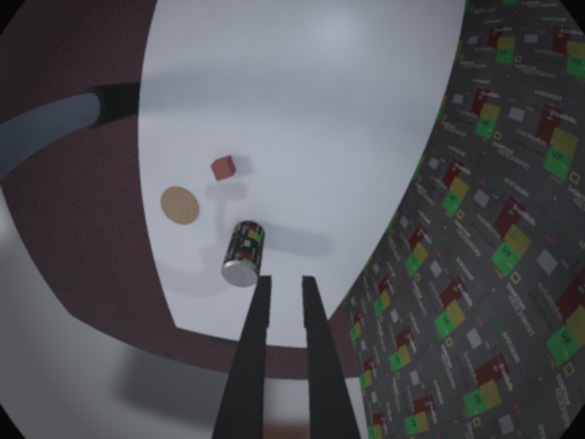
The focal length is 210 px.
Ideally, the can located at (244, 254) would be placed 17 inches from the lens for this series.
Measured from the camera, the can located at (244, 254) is 13.3 inches away.
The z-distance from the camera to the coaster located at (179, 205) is 15.6 inches.
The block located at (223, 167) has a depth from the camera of 13 inches.
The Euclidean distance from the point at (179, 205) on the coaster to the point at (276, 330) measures 21 inches.
